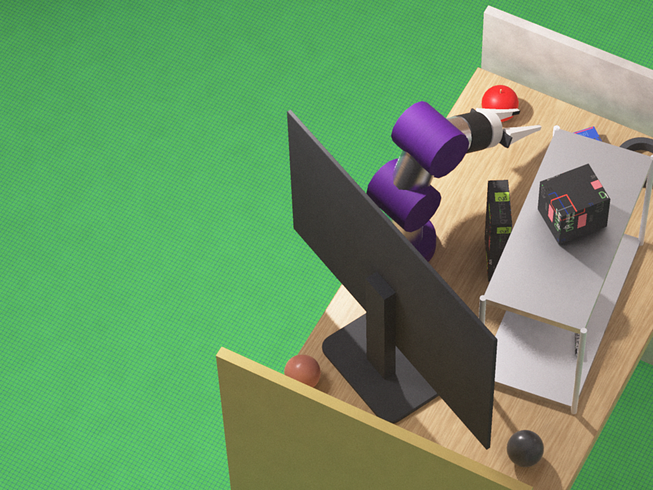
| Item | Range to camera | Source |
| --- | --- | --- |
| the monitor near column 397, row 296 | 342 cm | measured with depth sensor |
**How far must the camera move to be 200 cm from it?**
That would be 142 cm.

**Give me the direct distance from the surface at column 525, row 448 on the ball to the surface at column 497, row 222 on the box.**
I get 33 cm.

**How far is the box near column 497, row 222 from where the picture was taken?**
The camera is 356 cm from the box near column 497, row 222.

